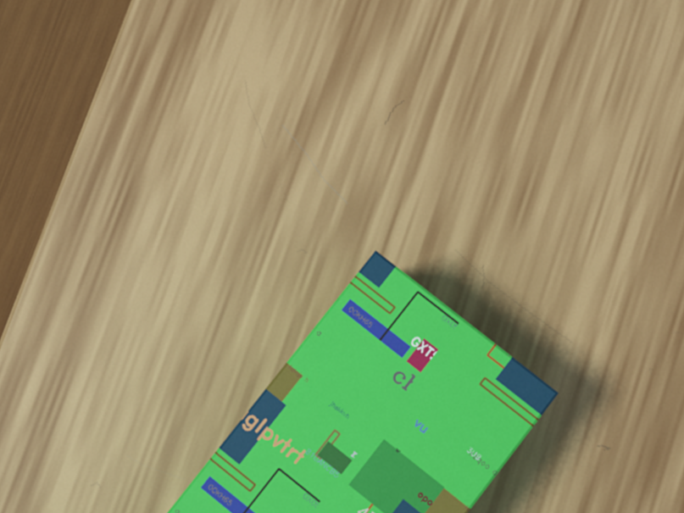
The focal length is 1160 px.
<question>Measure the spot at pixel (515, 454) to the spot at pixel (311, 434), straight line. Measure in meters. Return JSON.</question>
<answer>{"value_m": 0.098}</answer>
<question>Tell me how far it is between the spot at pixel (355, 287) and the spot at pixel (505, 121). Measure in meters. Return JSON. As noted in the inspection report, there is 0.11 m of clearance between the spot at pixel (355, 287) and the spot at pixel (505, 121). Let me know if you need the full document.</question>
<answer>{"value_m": 0.11}</answer>
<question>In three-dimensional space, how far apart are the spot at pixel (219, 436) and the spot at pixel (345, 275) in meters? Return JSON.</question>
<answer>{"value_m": 0.074}</answer>
